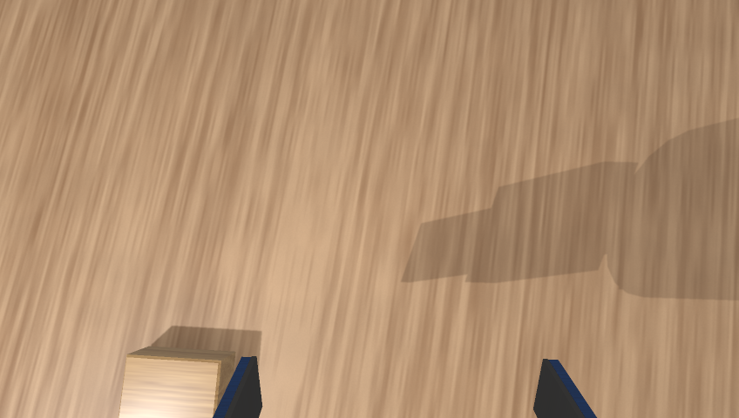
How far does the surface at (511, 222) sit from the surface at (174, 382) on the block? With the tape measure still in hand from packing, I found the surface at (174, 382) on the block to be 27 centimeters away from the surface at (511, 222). 27 centimeters
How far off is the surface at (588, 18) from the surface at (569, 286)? 22.1 centimeters
